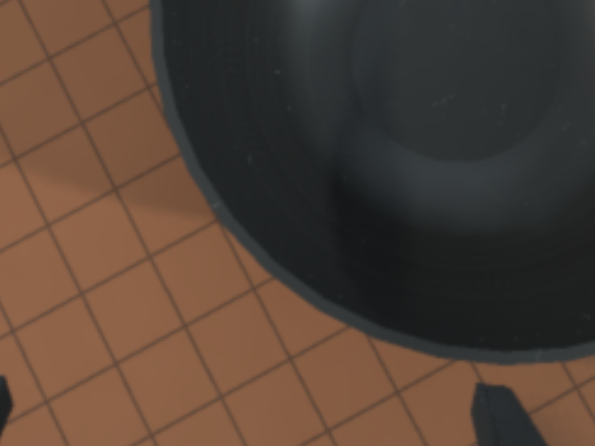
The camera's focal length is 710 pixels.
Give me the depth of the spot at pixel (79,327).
235 millimeters.
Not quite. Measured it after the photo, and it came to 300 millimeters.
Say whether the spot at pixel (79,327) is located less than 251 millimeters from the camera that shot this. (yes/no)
No.
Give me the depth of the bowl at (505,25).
285 millimeters.
